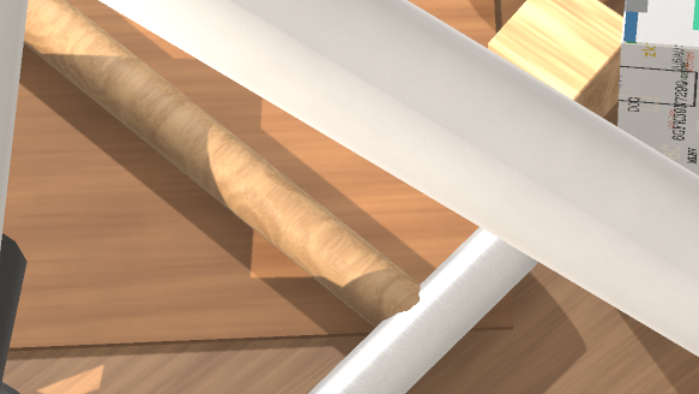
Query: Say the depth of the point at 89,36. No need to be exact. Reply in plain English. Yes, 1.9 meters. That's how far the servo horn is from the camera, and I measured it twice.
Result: The point at 89,36 sits 2.5 meters from the camera.
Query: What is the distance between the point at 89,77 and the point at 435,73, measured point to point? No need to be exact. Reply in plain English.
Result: Measured in 3D, the distance from the point at 89,77 to the point at 435,73 is 0.5 meters.
